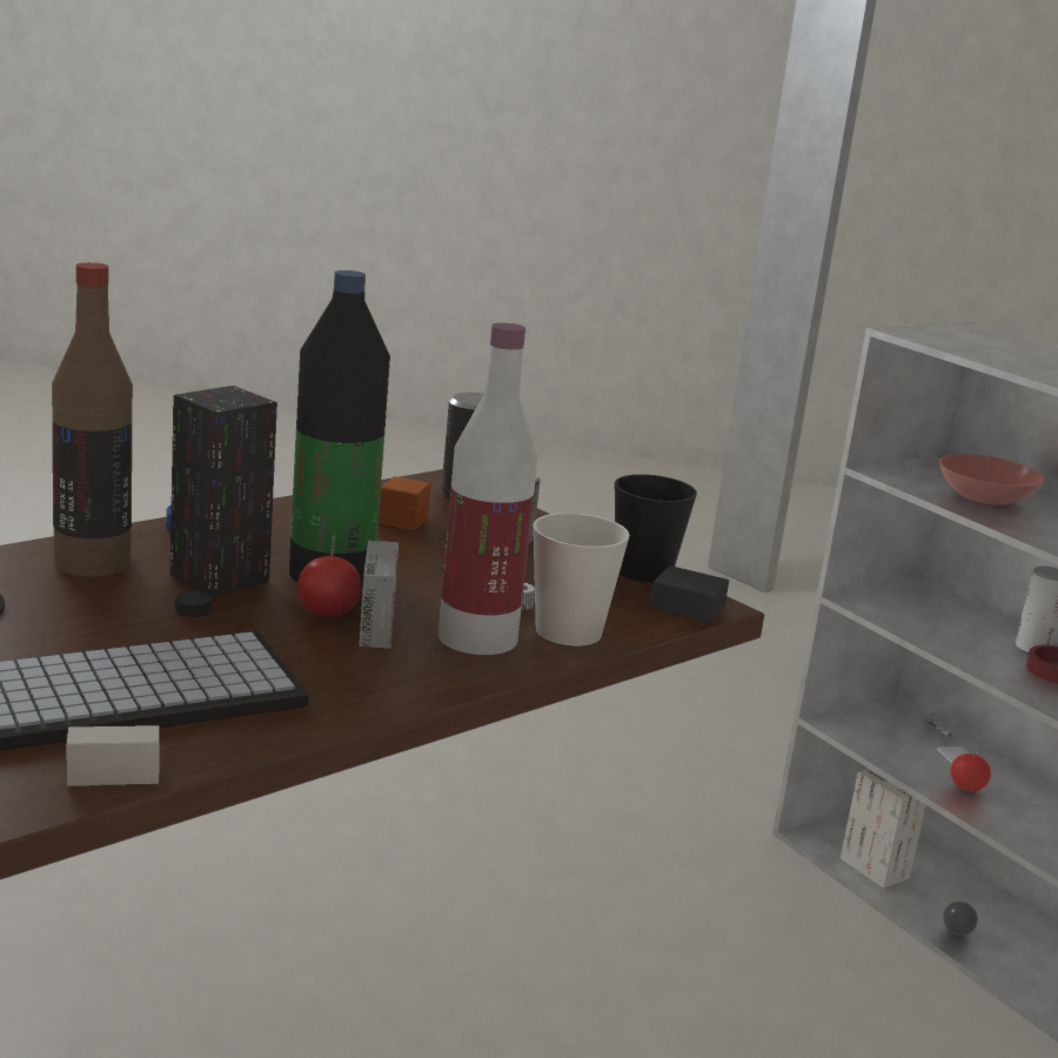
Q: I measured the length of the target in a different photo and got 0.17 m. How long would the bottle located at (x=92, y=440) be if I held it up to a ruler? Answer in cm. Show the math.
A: Distance ~ 141.1 cm
Edges: (92, 262), (92, 575)
Size in the image = 575 - 262 = 313 px
Focal length ~ 1470 px
Actual size = distance * size in the image / focal length = 141.1 * 313 / 1470 = 30.0 cm
